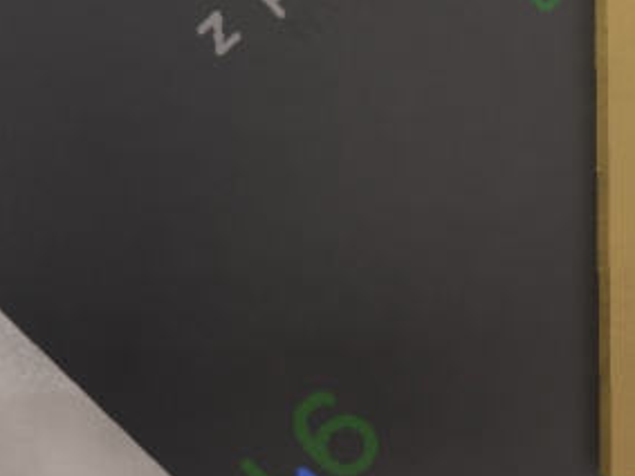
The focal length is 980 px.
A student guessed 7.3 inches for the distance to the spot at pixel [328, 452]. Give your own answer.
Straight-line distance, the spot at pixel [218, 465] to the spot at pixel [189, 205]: 1.3 inches.
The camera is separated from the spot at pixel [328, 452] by 5.1 inches.
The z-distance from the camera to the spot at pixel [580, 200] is 5.1 inches.
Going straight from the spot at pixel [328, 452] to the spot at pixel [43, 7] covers 2.6 inches.
